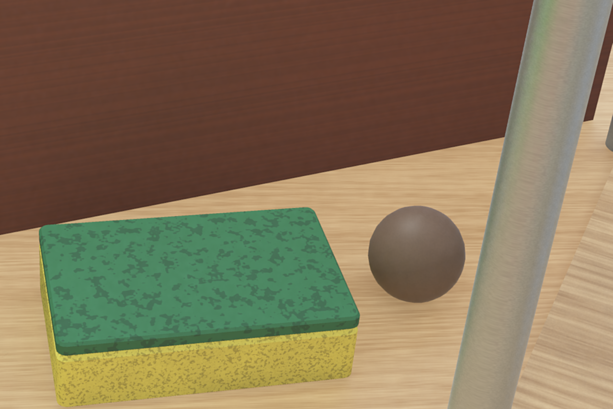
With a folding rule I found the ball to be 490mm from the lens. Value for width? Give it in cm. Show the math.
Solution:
Distance from the camera ≈ 49.0 cm, as given
Opposite edges: (382, 219), (451, 288)
Apparent size = √((451 - 382)² + (288 - 219)²) = 98 px
Focal length ≈ 1330 px
Real size = distance from the camera × apparent size / focal length = 49.0 × 98 / 1330 = 3.6 cm
